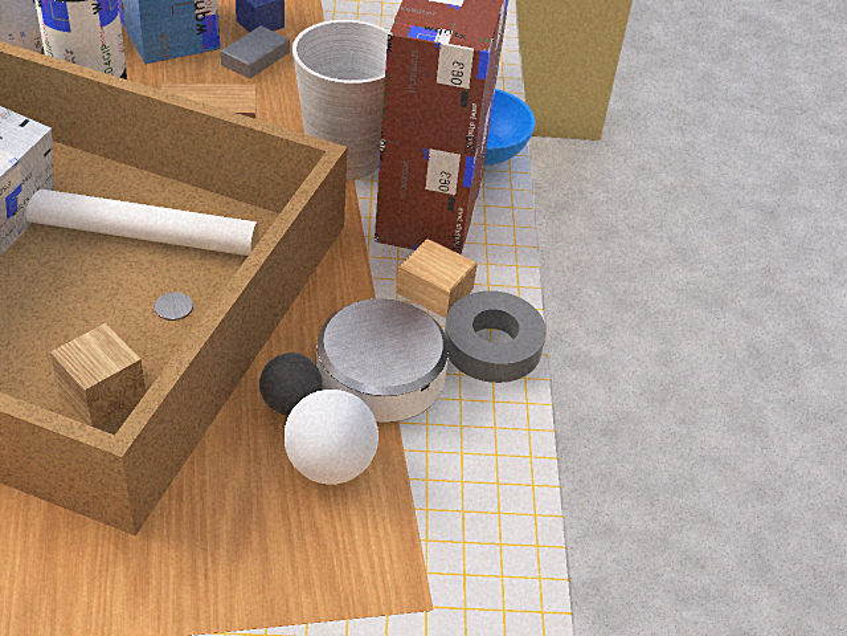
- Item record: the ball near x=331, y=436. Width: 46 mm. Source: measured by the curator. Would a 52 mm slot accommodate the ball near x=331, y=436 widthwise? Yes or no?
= Yes
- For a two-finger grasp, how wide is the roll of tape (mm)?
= 56
